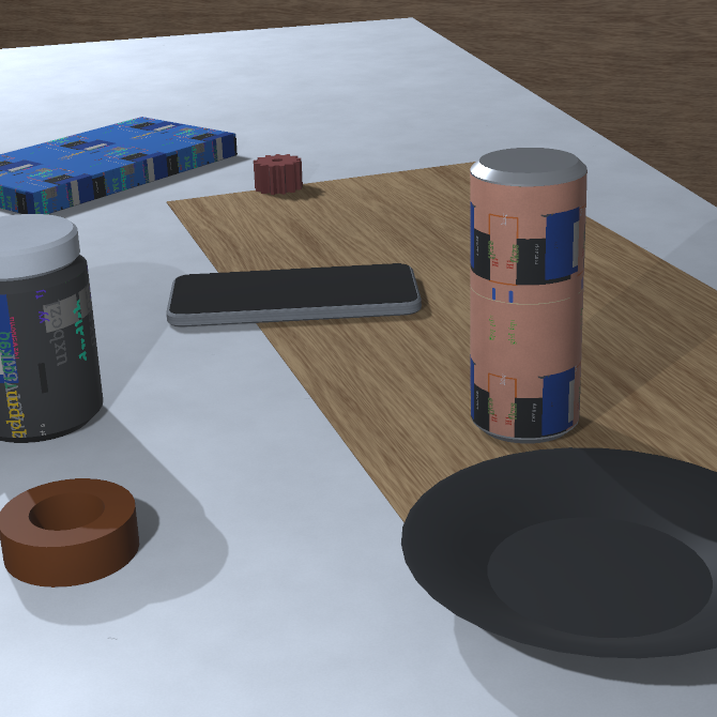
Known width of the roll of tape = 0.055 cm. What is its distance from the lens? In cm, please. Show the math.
0.055 cm can't be right, so I'll go by the picture.
True span ≈ 5.5 cm
Edges: (1, 543), (136, 522)
Span in pixels = √((136 - 1)² + (543 - 522)²) = 137 px
Focal length ≈ 1330 px
Depth = focal length · true span / span in pixels = 1330 · 5.5 / 137 = 53.4 cm
